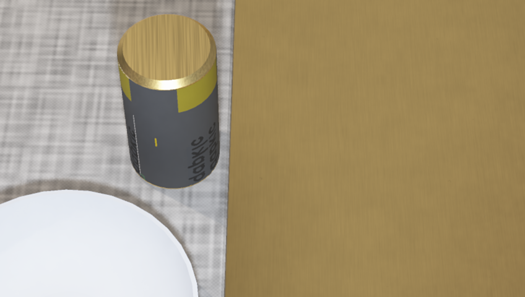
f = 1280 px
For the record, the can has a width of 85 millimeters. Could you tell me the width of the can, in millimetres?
85

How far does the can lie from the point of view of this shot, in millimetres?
1099

